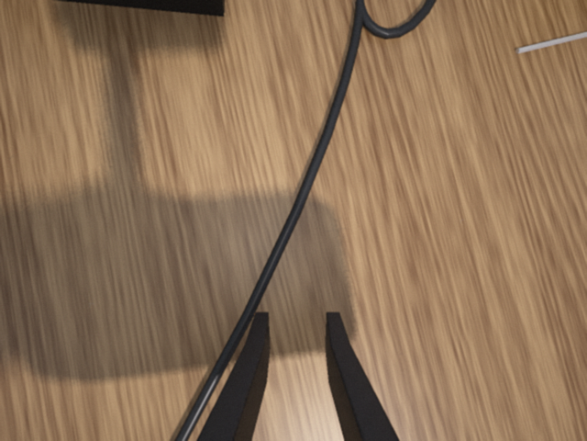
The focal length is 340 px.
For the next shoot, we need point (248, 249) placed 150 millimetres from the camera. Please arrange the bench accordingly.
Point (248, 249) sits 164 millimetres from the camera.
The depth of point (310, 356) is 162 millimetres.
